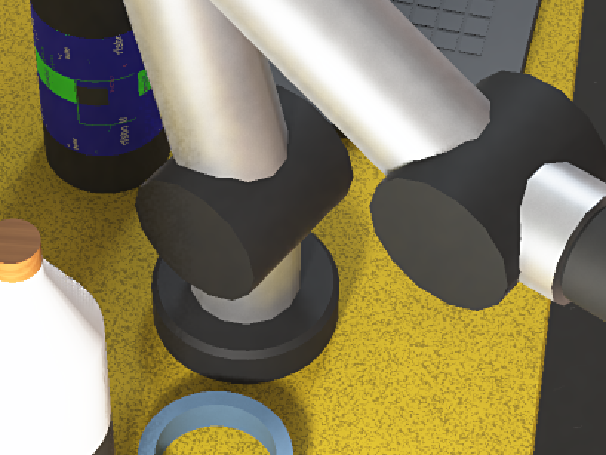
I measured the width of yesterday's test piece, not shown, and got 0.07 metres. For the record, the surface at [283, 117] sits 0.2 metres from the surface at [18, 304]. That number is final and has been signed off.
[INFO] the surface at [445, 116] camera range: 0.98 metres
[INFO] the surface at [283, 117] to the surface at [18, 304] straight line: 0.2 metres
